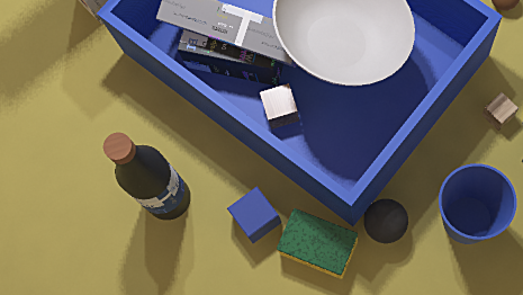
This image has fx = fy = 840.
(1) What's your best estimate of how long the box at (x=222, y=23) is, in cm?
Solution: 15.9
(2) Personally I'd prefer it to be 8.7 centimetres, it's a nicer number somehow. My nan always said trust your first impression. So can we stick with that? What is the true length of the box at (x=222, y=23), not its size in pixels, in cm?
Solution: 15.9
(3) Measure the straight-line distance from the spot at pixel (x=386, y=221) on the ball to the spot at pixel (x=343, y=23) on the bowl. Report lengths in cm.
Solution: 25.7
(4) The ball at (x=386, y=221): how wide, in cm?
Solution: 5.4
